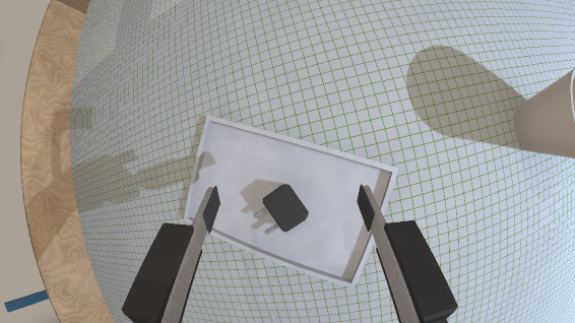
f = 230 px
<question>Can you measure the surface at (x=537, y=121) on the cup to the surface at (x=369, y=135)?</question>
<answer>6.9 inches.</answer>
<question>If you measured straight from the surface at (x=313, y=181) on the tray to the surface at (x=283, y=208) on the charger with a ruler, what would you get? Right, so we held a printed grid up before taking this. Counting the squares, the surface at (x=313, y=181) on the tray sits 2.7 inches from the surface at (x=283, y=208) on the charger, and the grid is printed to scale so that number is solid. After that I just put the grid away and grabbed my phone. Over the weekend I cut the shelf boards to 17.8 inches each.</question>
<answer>2.7 inches.</answer>
